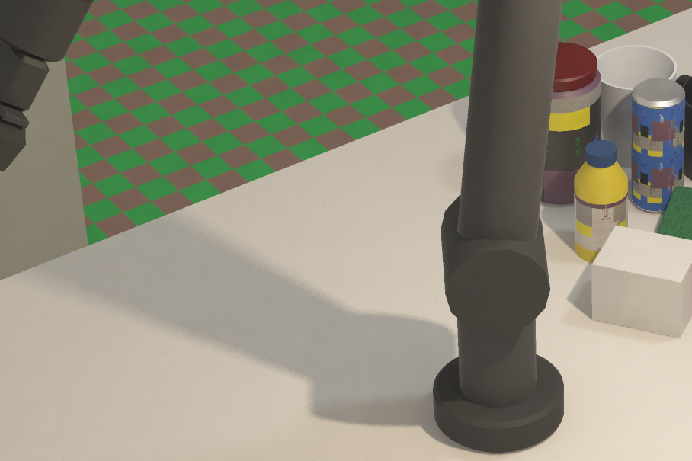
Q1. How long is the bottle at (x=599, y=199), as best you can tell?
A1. 0.11 metres.

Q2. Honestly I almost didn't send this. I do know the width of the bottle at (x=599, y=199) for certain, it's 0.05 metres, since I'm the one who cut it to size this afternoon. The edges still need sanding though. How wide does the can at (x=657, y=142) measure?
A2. 0.05 metres.

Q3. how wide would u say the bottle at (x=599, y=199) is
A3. 0.05 metres.

